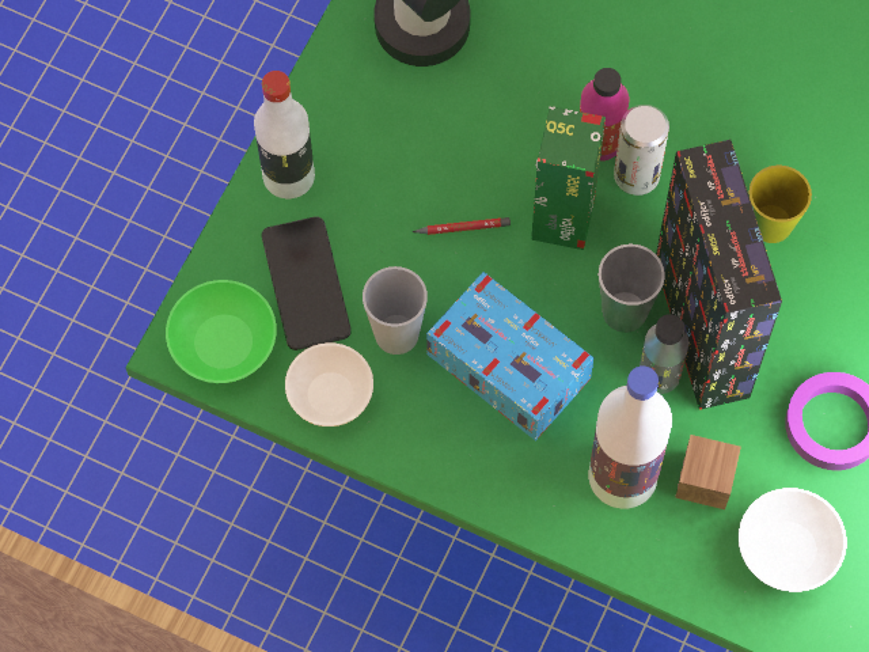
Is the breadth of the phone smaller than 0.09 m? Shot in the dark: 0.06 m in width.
yes

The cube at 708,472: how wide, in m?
roughly 0.05 m

